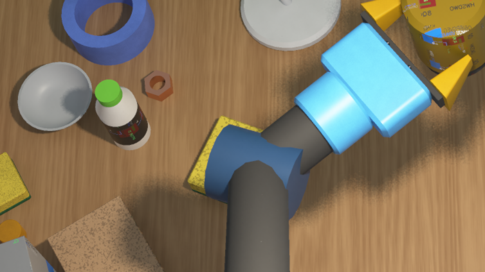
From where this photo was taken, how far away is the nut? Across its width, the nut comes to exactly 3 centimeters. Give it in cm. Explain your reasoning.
True size = 3.0 cm (from the question)
Edges: (145, 86), (172, 84)
Size in pixels = sqrt((172 - 145)**2 + (86 - 84)**2) = 27 px
Focal length ~ 1370 px
Distance from the camera = focal length * true size / size in pixels = 1370 * 3.0 / 27 = 152.2 cm
